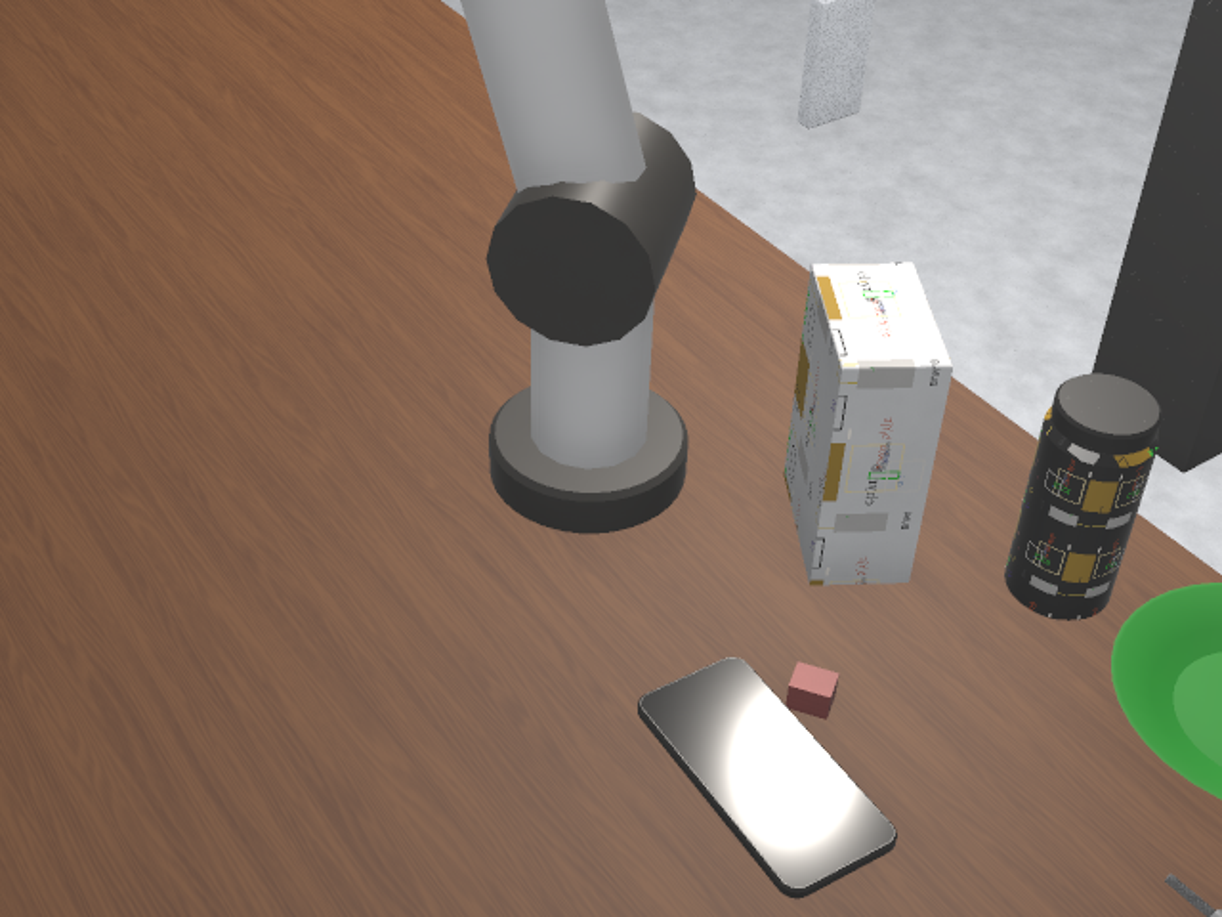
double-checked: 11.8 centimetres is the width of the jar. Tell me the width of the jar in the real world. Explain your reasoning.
Actual size ≈ 11.8 cm (as stated)
Answer: 11.8 cm
